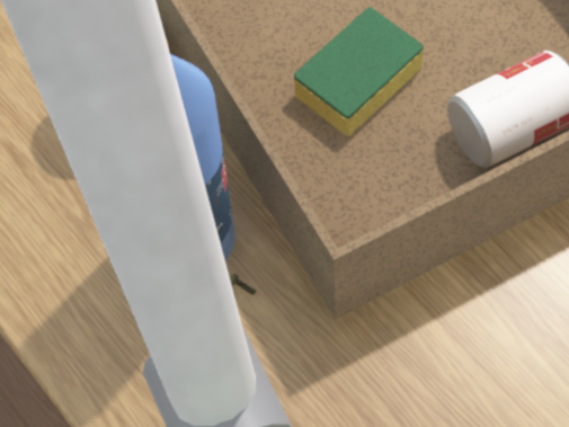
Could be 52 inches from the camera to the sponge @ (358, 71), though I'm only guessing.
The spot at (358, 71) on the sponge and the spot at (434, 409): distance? Approximately 13 inches
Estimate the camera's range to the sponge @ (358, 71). Approximately 54.9 inches
